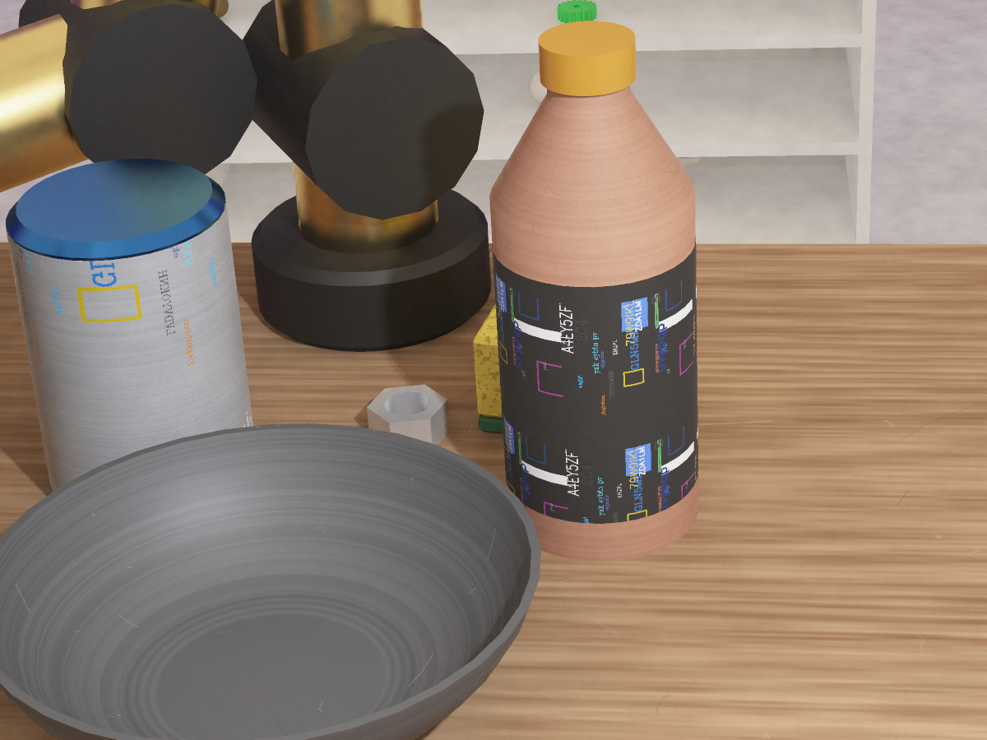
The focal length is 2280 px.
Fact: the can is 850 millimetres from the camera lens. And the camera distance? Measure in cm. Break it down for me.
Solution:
Depth ≈ 85.0 cm (as stated)
So the depth is 85.0 cm.
